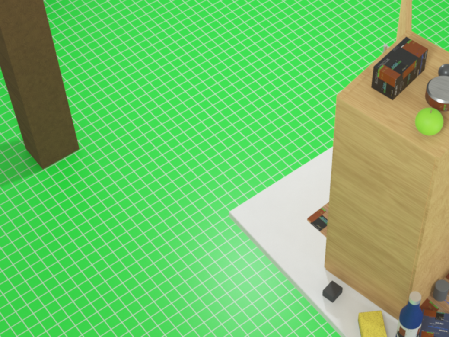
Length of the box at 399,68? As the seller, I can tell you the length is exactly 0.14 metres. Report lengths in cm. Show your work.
Real size ≈ 14.0 cm (from the question)
No estimate is needed, so the answer is 14.0 cm.
